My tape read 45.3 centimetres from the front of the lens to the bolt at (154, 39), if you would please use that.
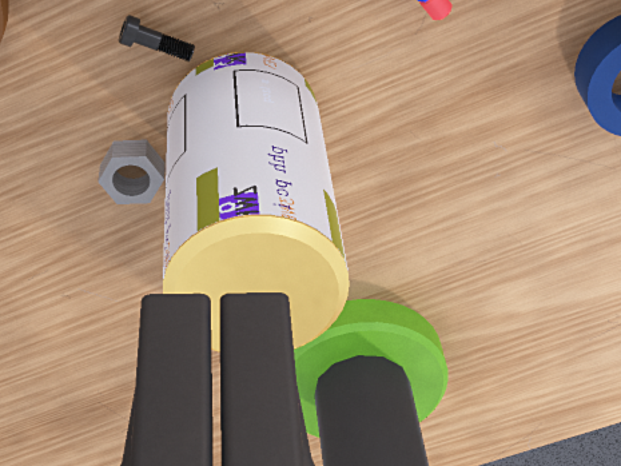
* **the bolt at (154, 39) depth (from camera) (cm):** 45.3
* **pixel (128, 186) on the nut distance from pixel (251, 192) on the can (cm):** 13.6
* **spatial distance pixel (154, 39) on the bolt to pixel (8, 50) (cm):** 6.7
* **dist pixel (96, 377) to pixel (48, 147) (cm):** 15.6
